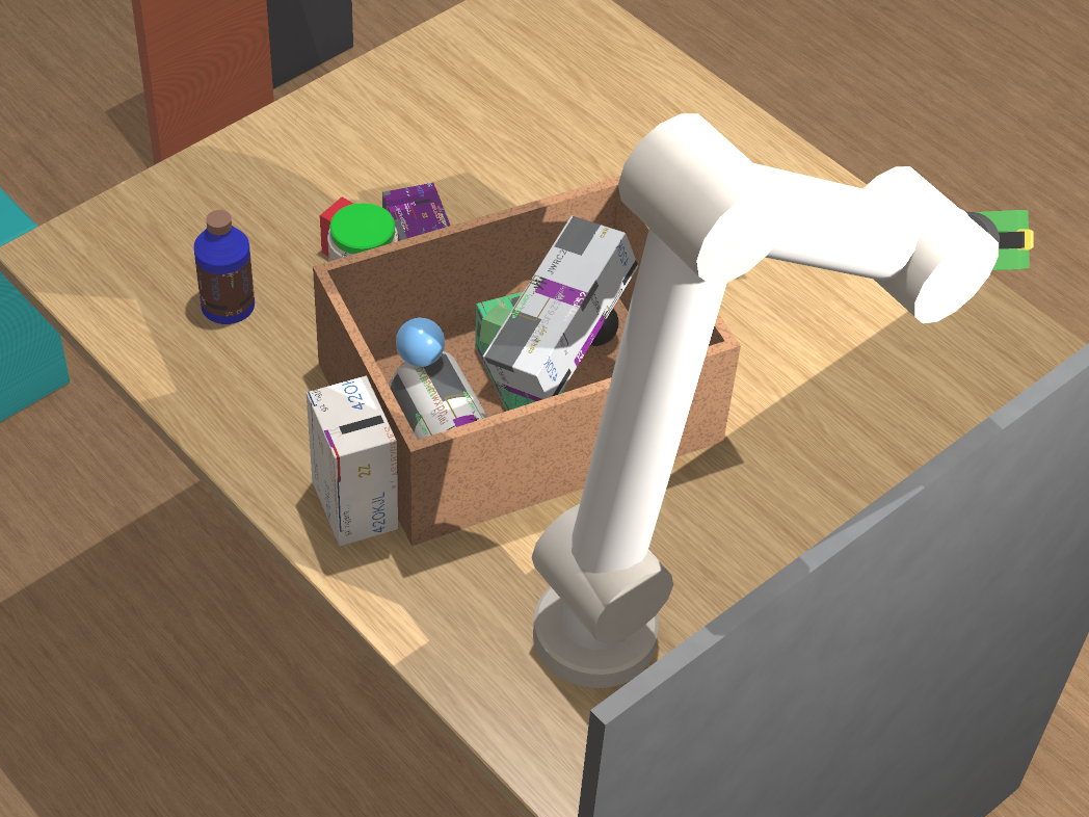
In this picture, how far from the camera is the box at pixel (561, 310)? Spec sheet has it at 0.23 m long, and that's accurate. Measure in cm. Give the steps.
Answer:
Real size = 23.0 cm (as stated)
Opposite edges: (511, 391), (611, 229)
Apparent size = sqrt((611 - 511)^2 + (391 - 229)^2) = 190 px
Focal length ≈ 2040 px
Distance = focal length * real size / apparent size = 2040 * 23.0 / 190 = 246.9 cm
